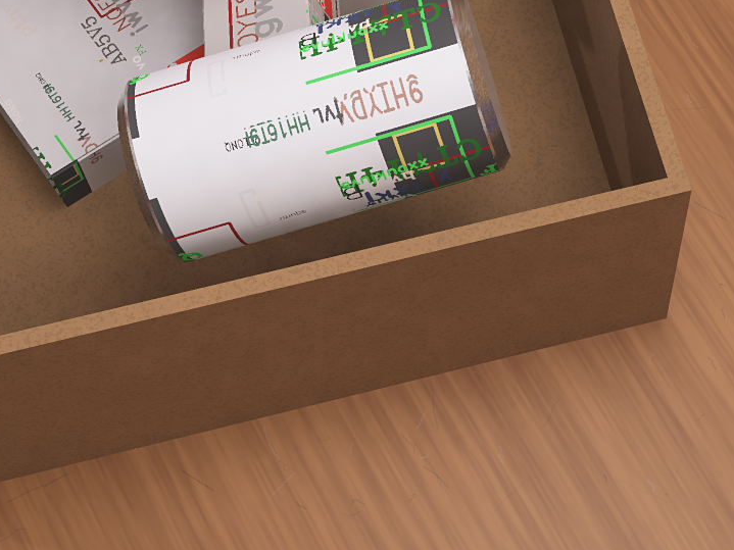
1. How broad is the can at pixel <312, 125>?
Around 6.5 centimeters across.
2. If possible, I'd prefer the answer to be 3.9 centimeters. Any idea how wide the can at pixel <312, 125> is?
6.5 centimeters
